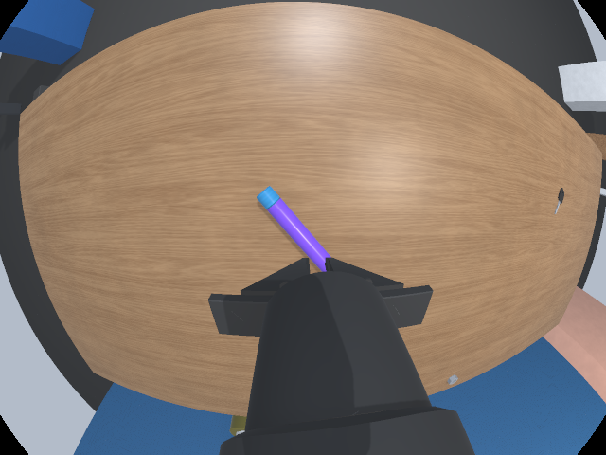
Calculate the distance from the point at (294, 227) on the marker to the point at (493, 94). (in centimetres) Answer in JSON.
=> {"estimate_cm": 28.8}
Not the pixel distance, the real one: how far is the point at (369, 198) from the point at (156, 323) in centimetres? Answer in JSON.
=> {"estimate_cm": 29.9}
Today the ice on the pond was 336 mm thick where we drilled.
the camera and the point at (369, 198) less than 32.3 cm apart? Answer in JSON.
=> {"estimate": true}
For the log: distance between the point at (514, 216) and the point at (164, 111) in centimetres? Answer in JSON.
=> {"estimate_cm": 43.9}
